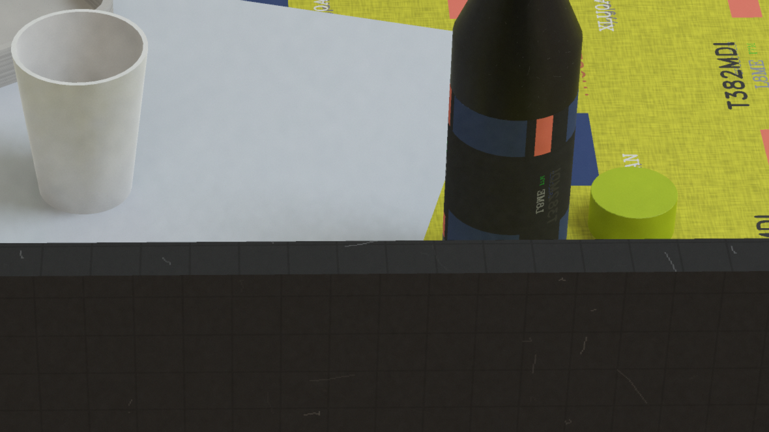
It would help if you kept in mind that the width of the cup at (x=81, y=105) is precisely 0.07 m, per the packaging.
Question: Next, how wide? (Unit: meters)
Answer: 0.07 m wide.

